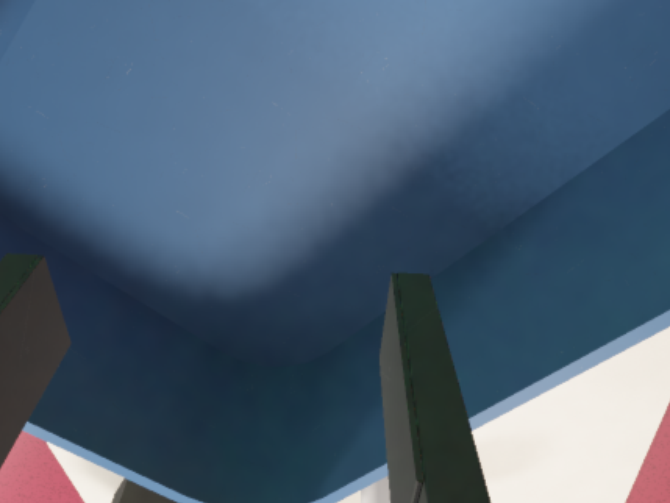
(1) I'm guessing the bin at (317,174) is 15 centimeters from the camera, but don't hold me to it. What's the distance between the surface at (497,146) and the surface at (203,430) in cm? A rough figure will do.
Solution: 14
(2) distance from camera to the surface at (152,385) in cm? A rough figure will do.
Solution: 19
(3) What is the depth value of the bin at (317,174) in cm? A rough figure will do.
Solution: 18
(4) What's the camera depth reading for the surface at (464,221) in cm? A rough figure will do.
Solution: 19
